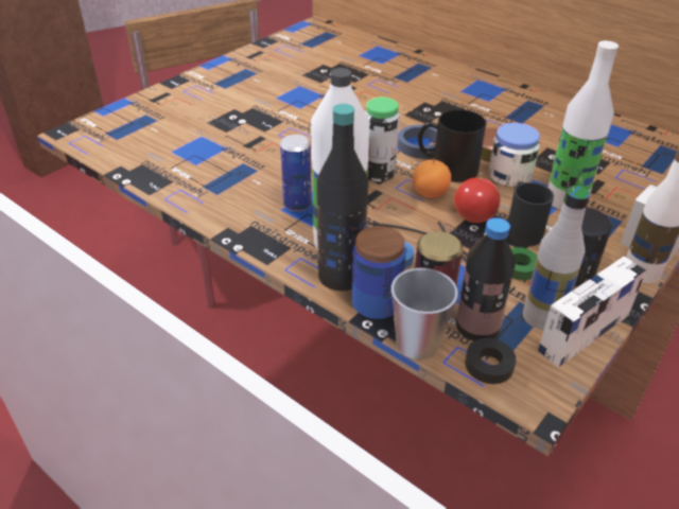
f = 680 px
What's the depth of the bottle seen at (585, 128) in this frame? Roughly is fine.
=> ~1.14 meters
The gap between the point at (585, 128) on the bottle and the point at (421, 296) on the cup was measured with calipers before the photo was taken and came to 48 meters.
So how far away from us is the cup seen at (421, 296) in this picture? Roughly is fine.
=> ~0.98 meters
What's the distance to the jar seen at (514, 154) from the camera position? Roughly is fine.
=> ~1.25 meters
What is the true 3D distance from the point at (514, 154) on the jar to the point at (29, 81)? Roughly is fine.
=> ~2.15 meters
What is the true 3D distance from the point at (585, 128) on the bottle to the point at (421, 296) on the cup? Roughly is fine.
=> I think there's been a mix-up: it looks like 0.43 meters, not 48 meters.
